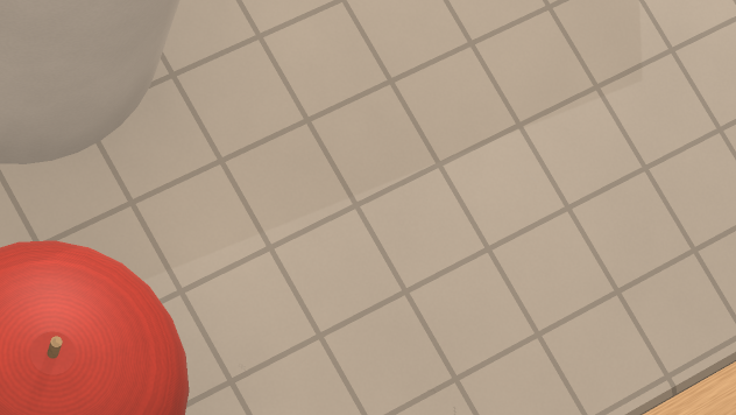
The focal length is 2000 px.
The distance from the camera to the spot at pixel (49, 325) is 44.9 centimetres.
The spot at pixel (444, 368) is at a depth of 53.4 centimetres.
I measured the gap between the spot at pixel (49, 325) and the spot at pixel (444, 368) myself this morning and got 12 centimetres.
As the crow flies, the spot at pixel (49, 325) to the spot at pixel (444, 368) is 12 centimetres.
